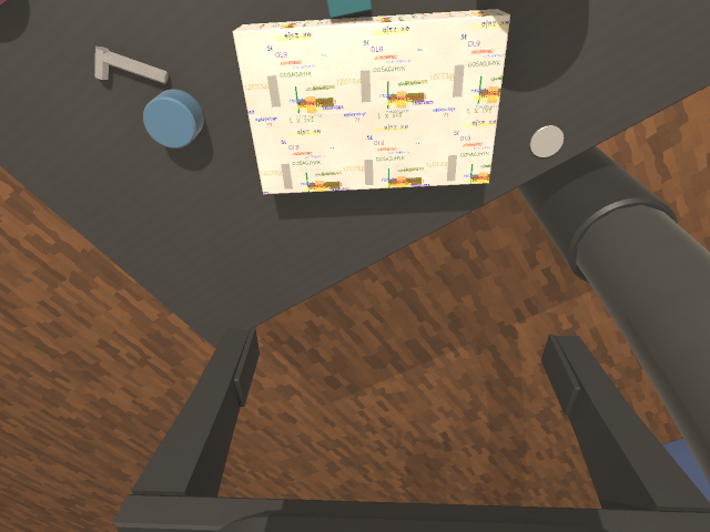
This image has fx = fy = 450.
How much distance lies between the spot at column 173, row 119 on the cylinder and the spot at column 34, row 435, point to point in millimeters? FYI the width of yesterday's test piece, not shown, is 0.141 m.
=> 2358 millimeters
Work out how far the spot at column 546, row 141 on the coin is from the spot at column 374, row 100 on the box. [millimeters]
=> 145 millimeters
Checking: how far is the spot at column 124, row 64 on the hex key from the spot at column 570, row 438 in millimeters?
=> 2303 millimeters
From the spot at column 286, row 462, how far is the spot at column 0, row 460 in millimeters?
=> 1377 millimeters
